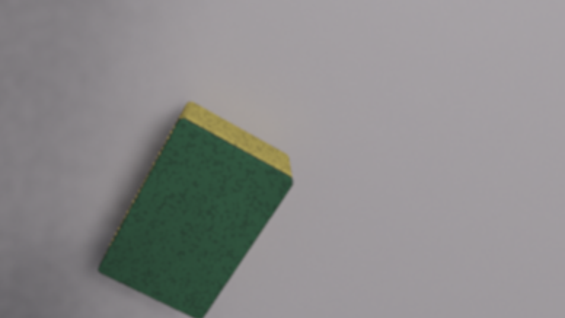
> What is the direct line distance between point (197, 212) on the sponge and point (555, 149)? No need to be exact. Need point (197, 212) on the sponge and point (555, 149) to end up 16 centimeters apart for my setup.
Approximately 20 centimeters.
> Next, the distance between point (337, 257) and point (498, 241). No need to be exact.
Approximately 10 centimeters.
